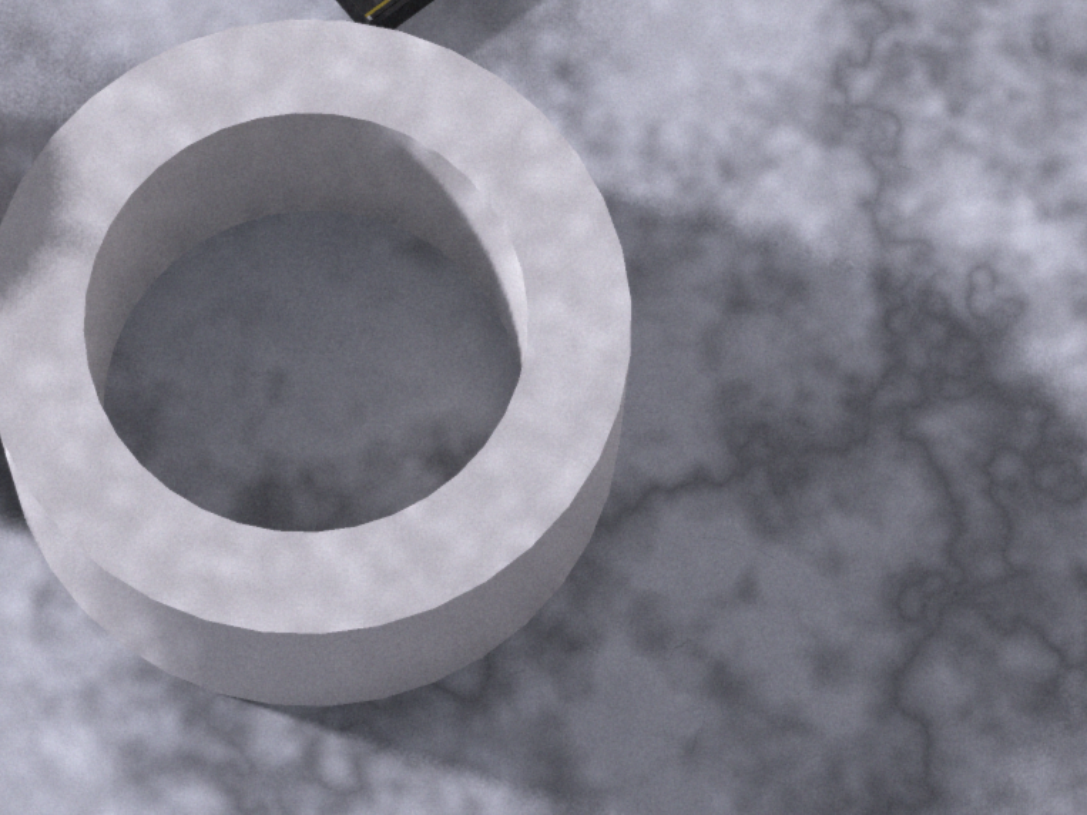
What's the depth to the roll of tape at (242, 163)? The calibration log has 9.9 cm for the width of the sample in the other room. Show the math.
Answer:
Actual size ≈ 11.0 cm
Edges: (6, 453), (625, 267)
Size in pixels = √((625 − 6)² + (453 − 267)²) = 646 px
Focal length ≈ 4560 px
Distance = focal length × actual size / size in pixels = 4560 × 11.0 / 646 = 77.6 cm
